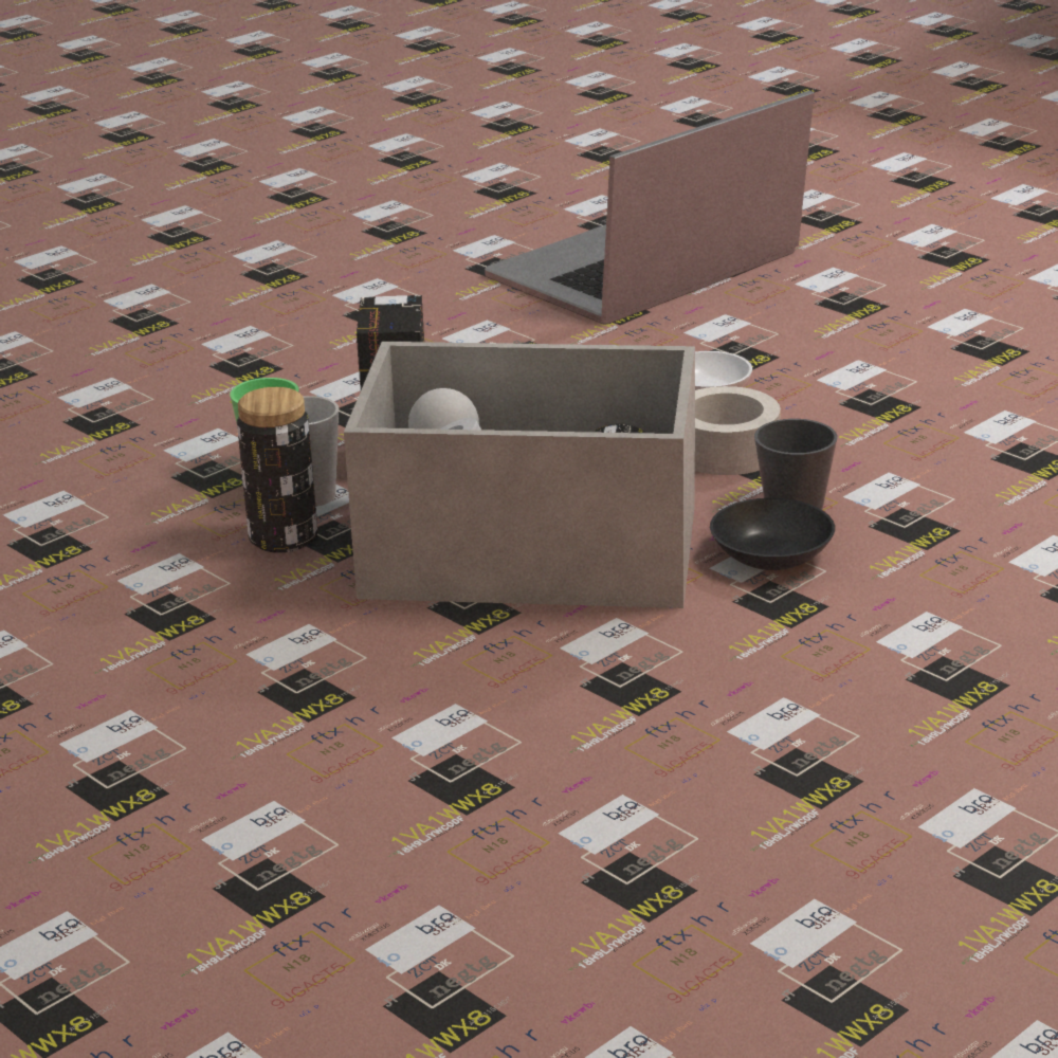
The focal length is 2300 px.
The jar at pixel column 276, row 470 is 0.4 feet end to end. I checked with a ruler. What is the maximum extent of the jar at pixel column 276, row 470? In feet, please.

0.4 feet

